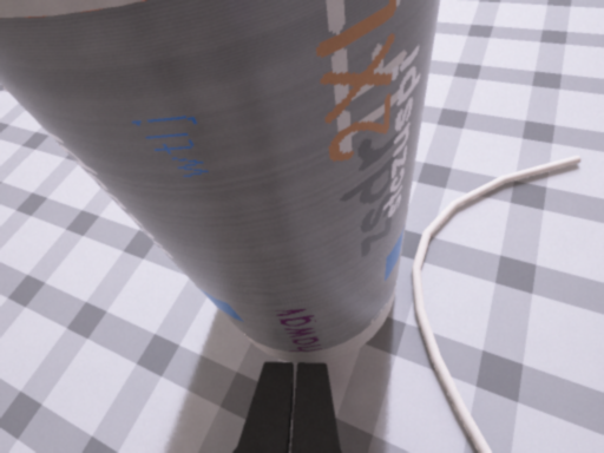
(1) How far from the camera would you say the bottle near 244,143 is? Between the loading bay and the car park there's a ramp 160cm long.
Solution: 3.7cm.
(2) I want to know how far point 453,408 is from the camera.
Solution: 10.6cm.
